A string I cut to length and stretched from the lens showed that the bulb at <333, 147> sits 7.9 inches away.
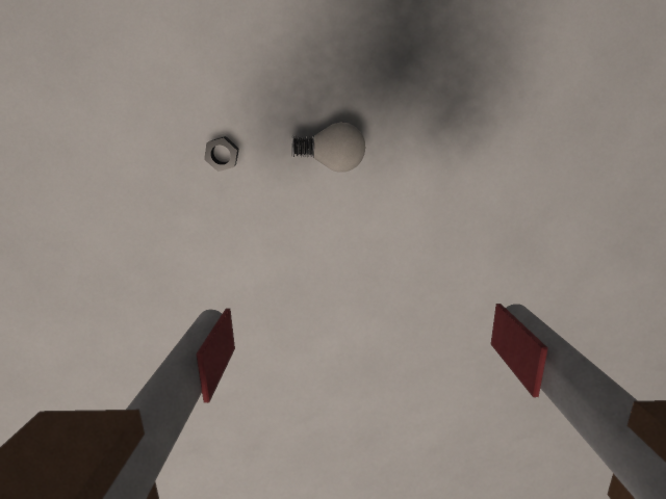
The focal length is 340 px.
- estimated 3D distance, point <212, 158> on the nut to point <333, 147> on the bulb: 3 inches
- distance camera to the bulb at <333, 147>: 7.9 inches
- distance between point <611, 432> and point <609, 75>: 10.2 inches
